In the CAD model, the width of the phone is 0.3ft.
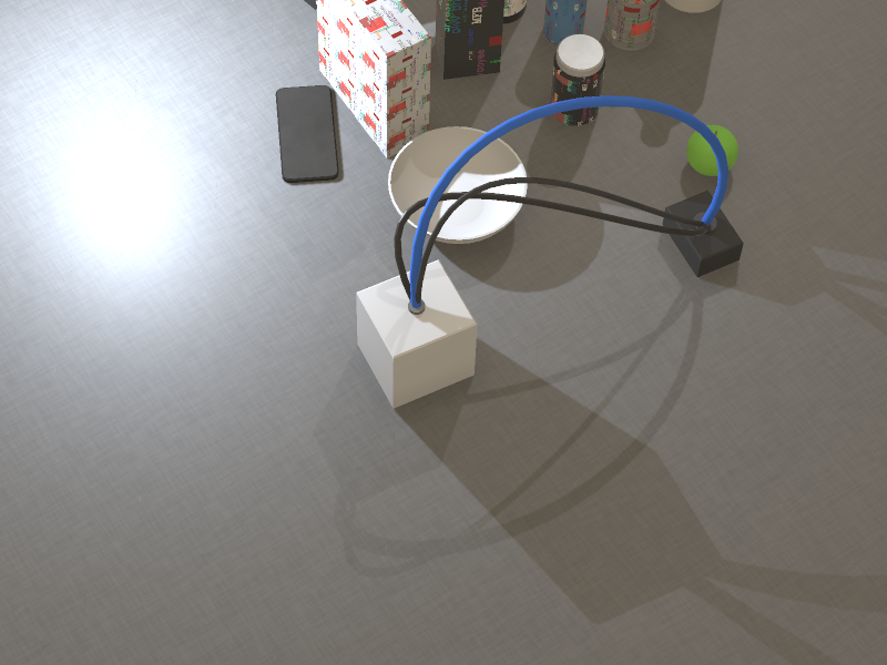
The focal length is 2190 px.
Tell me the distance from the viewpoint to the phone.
12.1ft.

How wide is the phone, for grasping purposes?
0.3ft.

